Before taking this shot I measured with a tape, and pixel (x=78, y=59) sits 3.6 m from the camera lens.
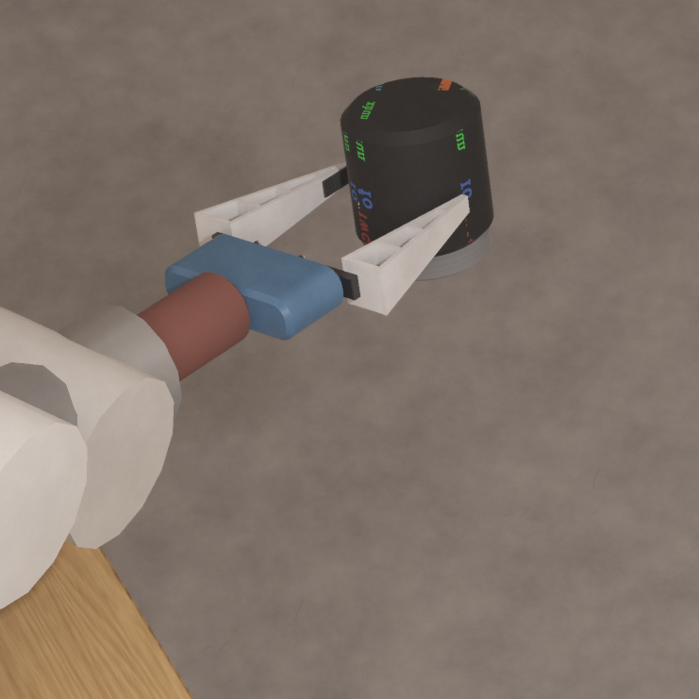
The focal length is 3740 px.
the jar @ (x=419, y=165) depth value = 2.1 m
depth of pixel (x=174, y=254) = 3.4 m
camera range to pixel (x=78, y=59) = 3.6 m
